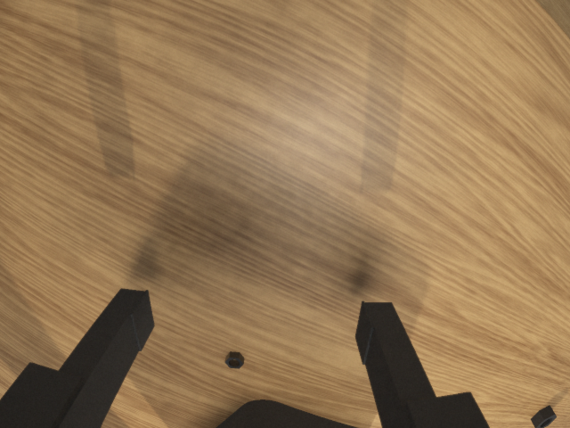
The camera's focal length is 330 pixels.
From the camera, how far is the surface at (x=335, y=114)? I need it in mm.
127
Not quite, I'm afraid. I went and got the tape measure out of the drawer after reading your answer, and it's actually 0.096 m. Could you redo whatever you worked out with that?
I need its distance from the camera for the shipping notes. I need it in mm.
96
